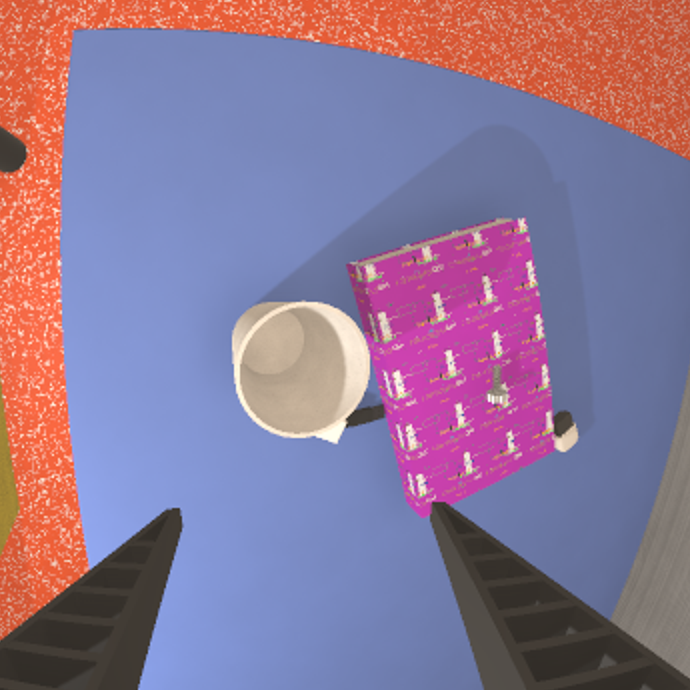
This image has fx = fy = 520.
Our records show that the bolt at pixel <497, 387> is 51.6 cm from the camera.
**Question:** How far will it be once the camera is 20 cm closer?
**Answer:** 31.6 cm

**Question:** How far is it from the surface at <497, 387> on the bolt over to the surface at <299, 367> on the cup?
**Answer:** 20.3 cm

